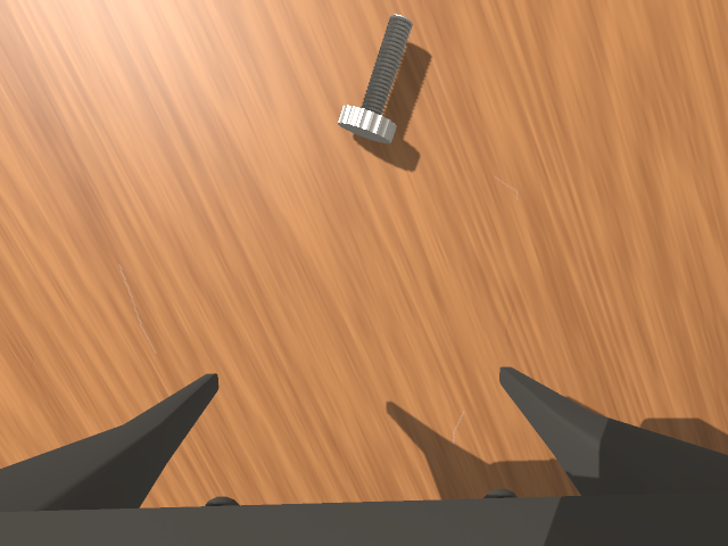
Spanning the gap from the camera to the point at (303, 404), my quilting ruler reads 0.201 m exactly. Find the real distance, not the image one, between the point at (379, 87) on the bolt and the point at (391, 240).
0.065 m
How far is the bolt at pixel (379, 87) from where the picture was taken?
The camera is 0.158 m from the bolt at pixel (379, 87).
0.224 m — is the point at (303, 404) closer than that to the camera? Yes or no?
Yes
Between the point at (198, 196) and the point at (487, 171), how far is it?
0.132 m
